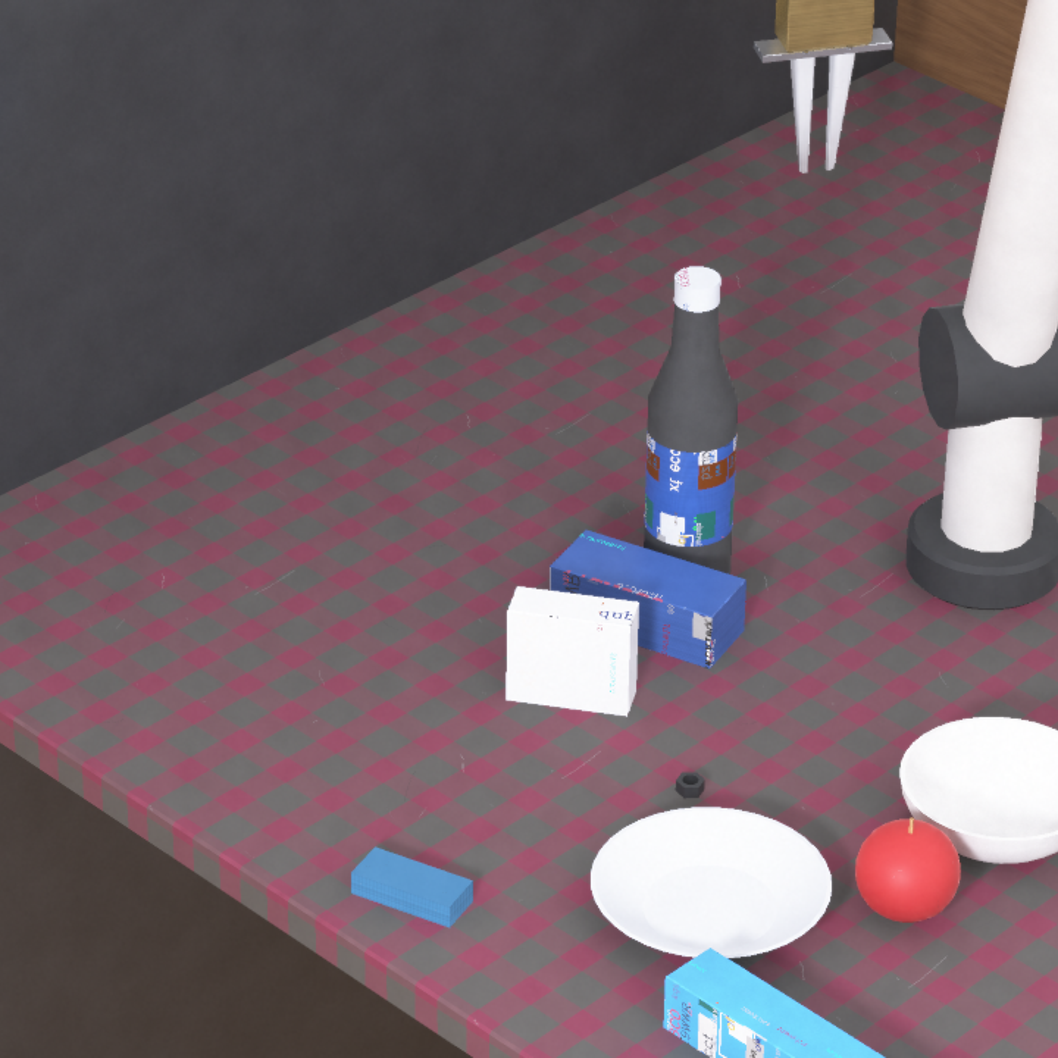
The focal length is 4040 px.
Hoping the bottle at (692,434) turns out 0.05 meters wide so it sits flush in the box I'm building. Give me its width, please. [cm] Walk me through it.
Distance from the camera ≈ 267.0 cm
Edges: (649, 417), (737, 421)
Size in pixels = √((737 − 649)² + (421 − 417)²) = 88 px
Actual size = distance from the camera × size in pixels ÷ focal length = 267.0 × 88 ÷ 4040 = 5.8 cm
